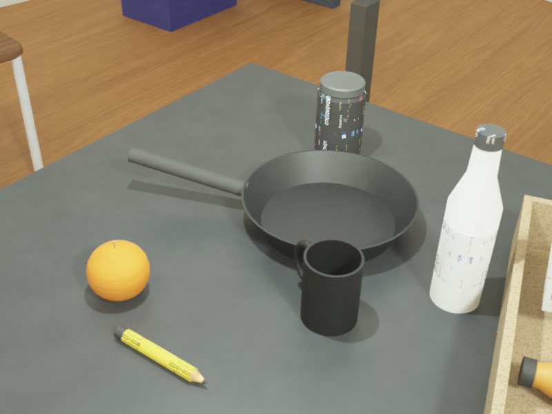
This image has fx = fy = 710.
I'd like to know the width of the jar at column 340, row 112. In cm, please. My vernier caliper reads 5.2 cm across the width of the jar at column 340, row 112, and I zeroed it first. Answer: 5.2 centimeters
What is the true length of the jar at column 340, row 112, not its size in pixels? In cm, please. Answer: 8.8 centimeters
